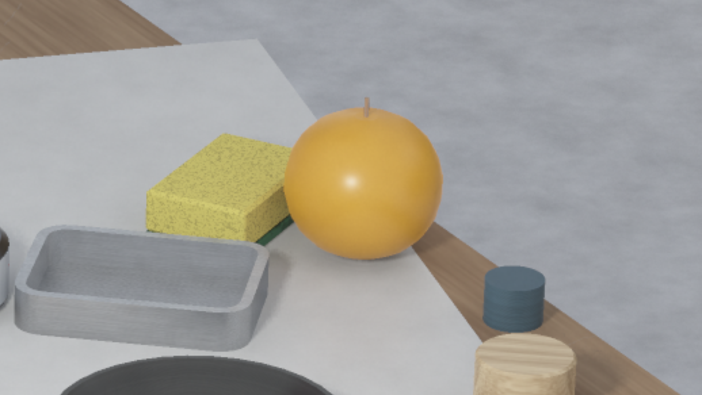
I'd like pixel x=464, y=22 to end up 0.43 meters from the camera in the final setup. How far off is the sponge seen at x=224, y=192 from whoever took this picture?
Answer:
about 2.87 meters
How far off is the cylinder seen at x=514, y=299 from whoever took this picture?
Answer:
about 2.79 meters
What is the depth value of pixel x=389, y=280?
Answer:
about 2.85 meters
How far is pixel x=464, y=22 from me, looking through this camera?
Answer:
about 5.39 meters
